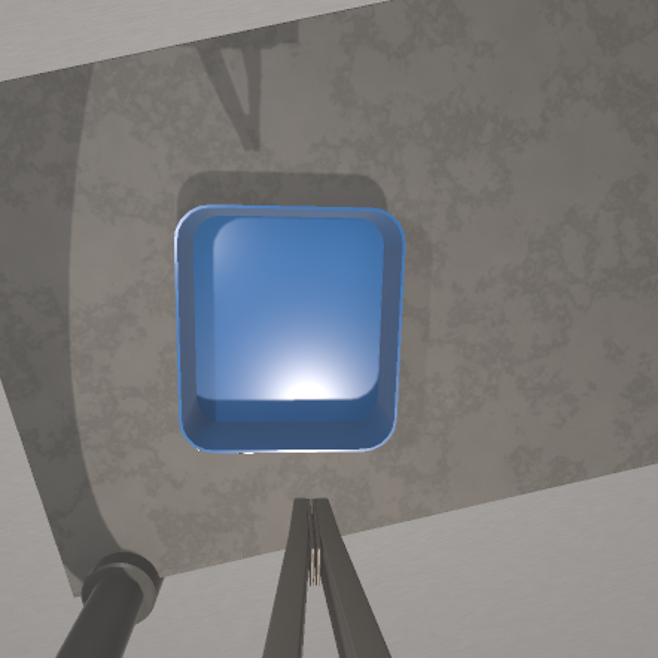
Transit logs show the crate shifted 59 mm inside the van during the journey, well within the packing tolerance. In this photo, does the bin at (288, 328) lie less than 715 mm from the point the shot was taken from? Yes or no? Yes
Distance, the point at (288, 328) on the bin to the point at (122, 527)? 325 mm
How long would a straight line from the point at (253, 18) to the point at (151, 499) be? 1328 mm
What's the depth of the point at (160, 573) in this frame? 491 mm
